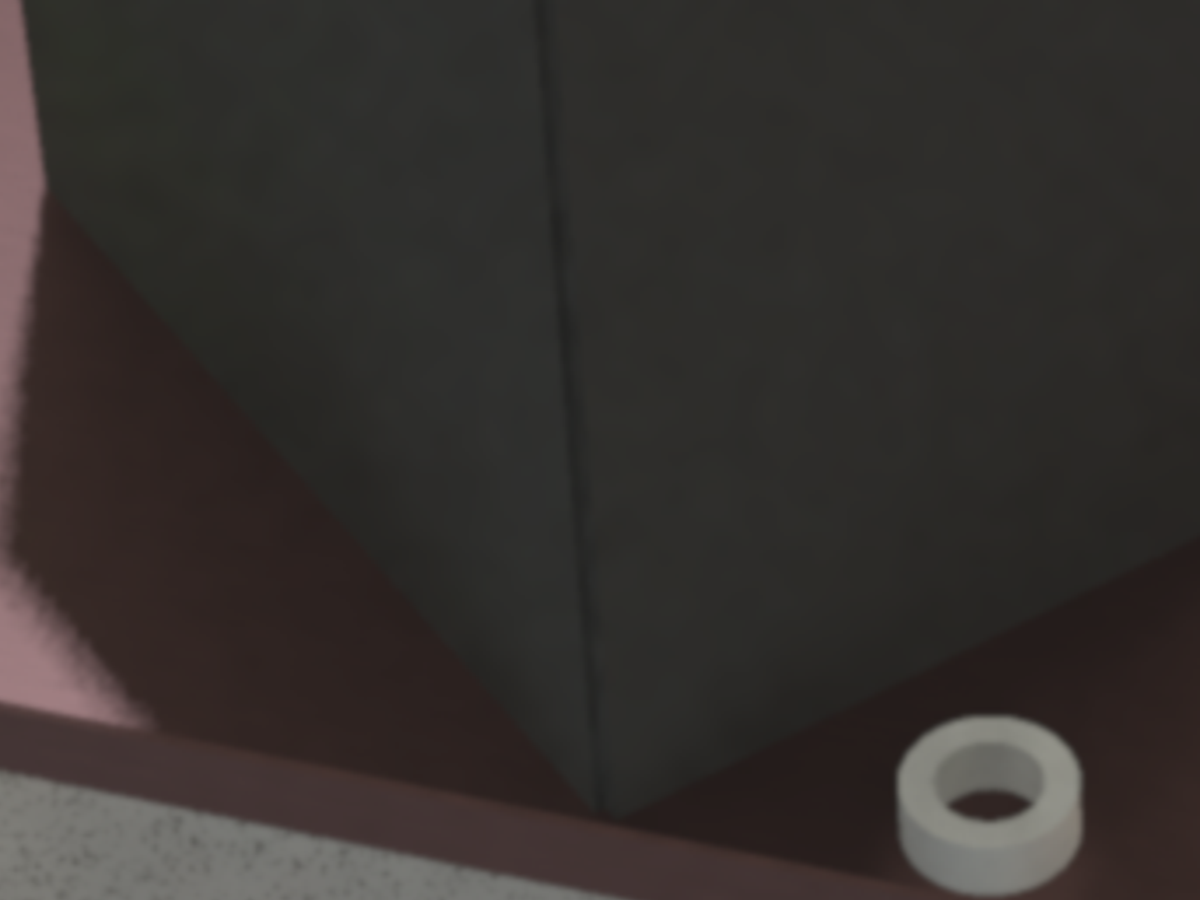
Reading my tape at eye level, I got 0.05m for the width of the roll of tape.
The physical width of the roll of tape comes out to 0.05m.
